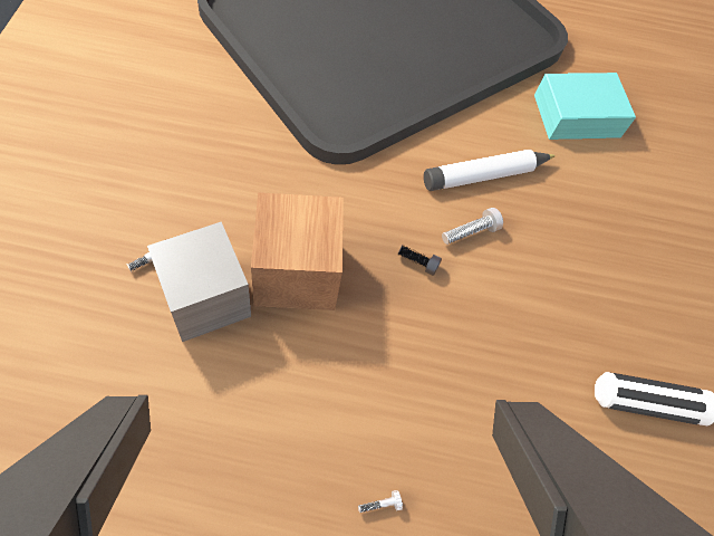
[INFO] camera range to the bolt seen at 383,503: 305 millimeters
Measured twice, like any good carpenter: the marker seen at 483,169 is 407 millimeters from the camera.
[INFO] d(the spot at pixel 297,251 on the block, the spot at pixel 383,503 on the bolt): 136 millimeters
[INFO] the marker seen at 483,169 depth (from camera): 407 millimeters
